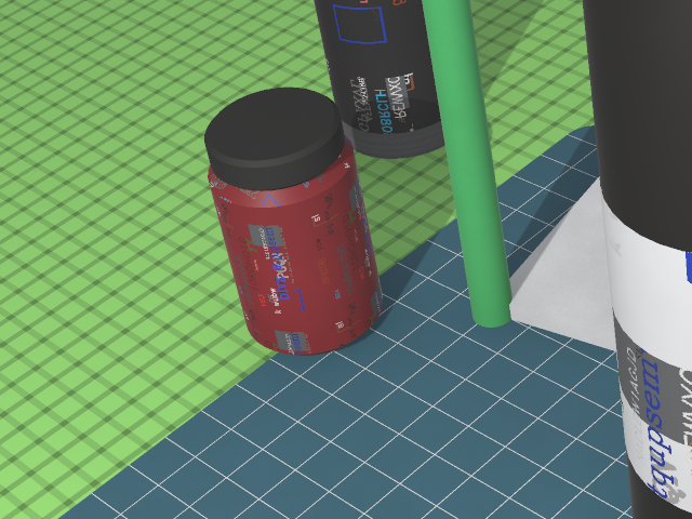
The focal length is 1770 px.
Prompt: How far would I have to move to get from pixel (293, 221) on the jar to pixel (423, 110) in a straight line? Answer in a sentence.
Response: In the real scene, pixel (293, 221) on the jar and pixel (423, 110) are separated by 6.5 inches, point to point.

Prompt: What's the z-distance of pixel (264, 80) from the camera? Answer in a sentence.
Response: Measured from the camera, pixel (264, 80) is 37.4 inches away.

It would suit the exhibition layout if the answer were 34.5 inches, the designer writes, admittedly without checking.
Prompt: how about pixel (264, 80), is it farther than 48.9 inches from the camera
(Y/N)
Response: N

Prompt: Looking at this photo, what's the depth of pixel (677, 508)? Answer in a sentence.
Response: The distance between the lens and pixel (677, 508) is 23.9 inches.

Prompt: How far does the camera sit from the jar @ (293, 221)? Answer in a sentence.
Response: The camera is separated from the jar @ (293, 221) by 28 inches.

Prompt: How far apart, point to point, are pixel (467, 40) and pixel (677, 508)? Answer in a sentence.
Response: Between pixel (467, 40) and pixel (677, 508), the distance is 7.6 inches.

